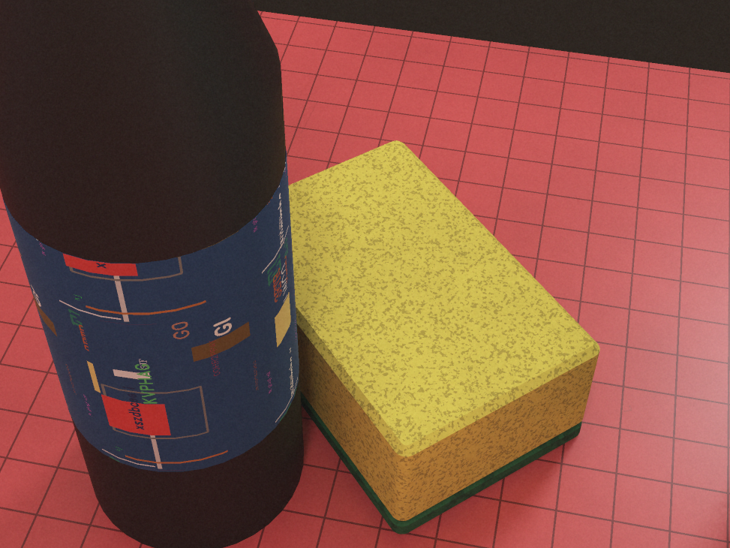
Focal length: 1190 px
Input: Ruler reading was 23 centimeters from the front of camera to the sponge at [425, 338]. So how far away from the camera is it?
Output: 23 centimeters.
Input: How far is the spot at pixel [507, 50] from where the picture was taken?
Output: Depth: 33.8 centimeters.
